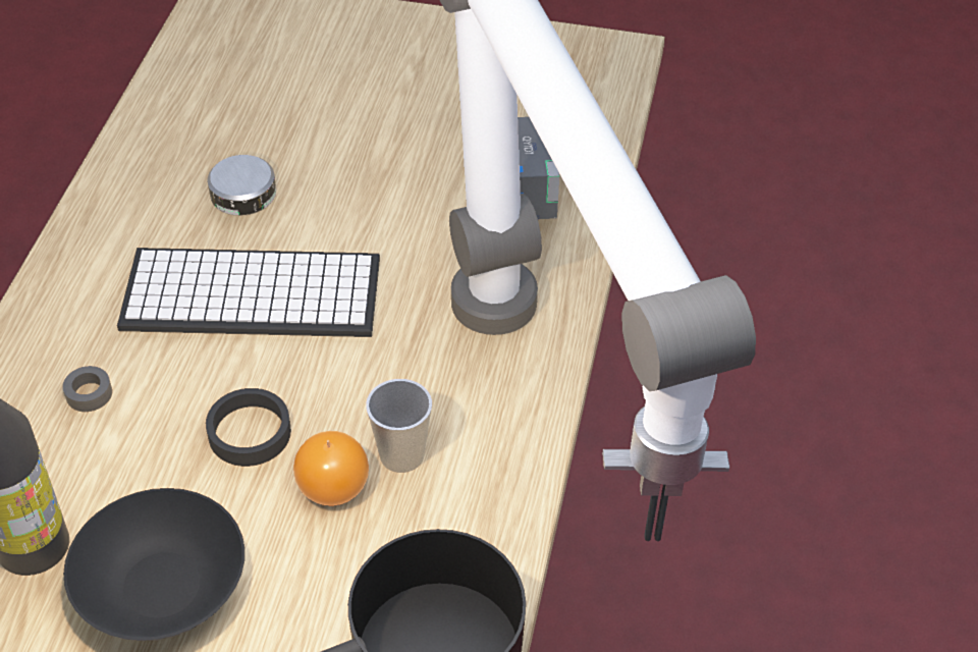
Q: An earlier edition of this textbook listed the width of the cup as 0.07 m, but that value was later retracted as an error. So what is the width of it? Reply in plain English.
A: The cup: about 0.06 m.
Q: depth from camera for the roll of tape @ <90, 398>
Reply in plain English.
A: Depth: 1.7 m.
